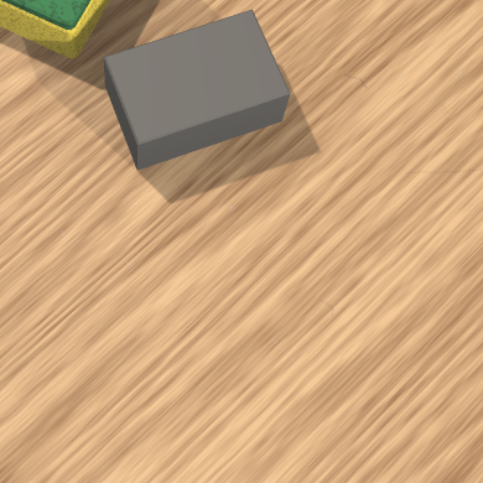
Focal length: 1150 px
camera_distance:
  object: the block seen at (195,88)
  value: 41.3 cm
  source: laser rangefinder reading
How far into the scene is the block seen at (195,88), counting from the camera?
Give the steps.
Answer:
Distance from the camera ≈ 41.3 cm (from the question)
So the depth is 41.3 cm.
